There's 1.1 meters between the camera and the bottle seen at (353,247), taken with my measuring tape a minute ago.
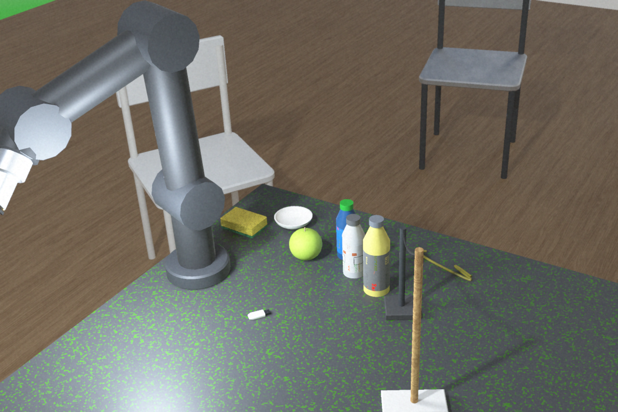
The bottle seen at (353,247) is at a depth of 1.1 meters.
